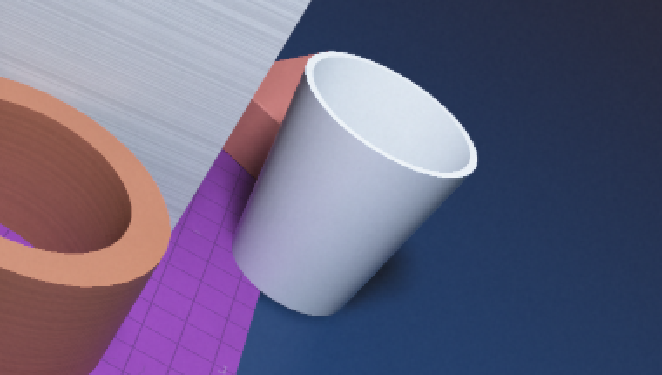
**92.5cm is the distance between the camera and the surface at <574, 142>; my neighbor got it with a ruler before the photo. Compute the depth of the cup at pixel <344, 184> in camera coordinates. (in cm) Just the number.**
57.1

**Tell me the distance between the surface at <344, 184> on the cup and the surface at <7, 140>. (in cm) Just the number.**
12.9

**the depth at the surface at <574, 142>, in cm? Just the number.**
92.5

